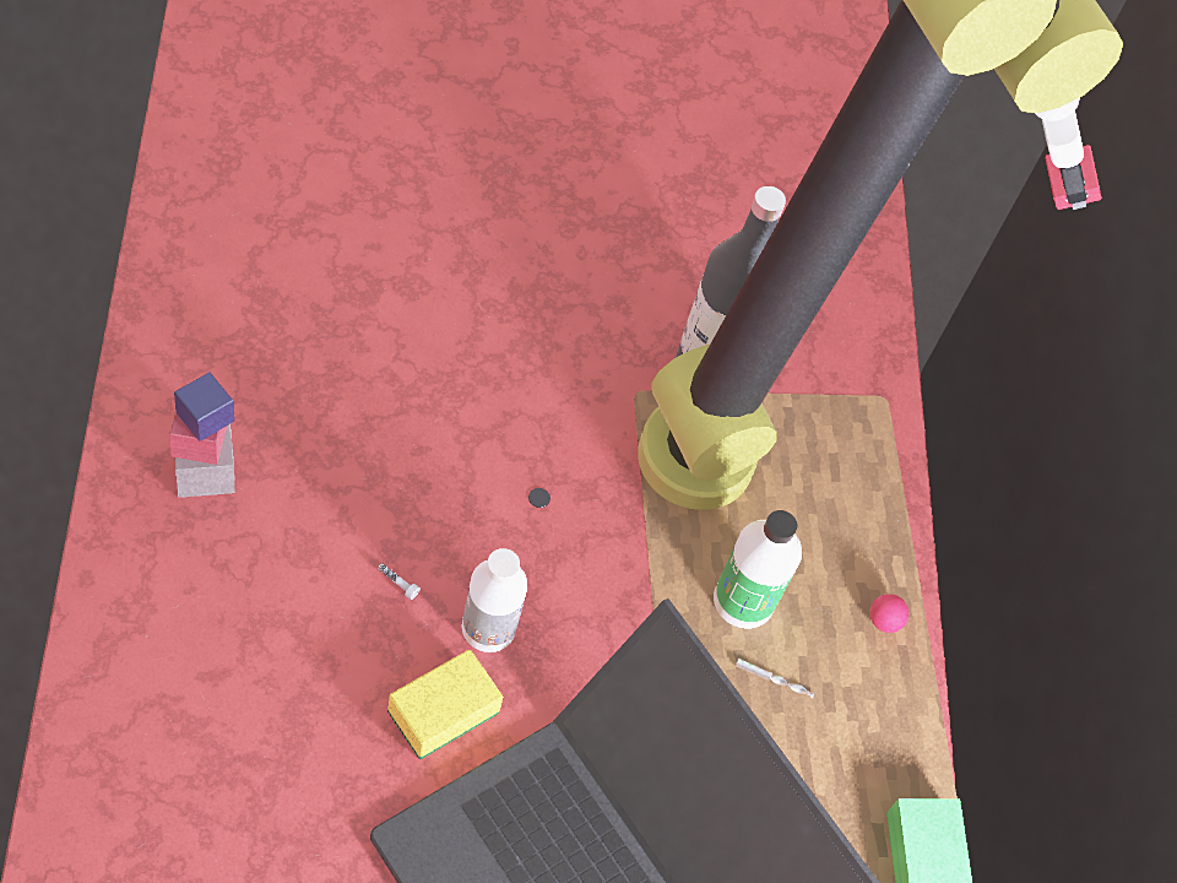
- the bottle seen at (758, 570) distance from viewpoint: 178 centimetres
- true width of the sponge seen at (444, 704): 7 centimetres
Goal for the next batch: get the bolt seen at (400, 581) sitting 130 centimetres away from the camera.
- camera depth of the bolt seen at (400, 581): 184 centimetres
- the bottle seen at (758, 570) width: 6 centimetres
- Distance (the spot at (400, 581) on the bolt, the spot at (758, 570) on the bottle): 36 centimetres
